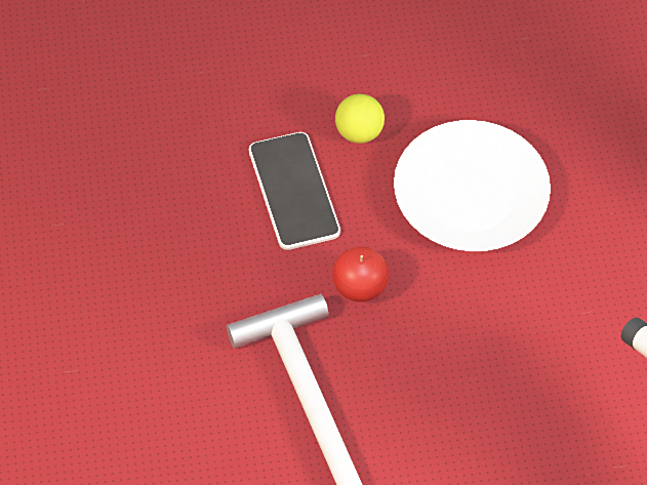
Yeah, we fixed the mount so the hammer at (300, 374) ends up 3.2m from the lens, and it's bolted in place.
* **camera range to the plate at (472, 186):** 3.41m
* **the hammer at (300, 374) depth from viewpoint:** 3.2m
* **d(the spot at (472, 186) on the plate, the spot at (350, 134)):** 0.2m
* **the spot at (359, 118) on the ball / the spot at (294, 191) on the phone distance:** 0.15m
